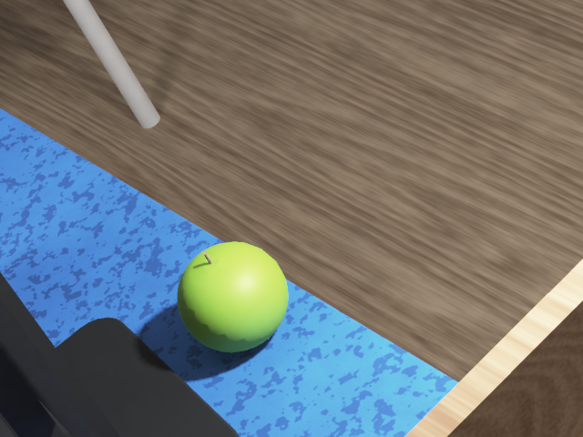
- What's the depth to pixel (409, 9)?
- Somewhere near 2.89 m.
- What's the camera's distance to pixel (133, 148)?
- It's about 2.93 m away.
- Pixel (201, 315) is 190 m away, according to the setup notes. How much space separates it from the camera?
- That 190 m doesn't fit this picture. I'd estimate 1.52 m.
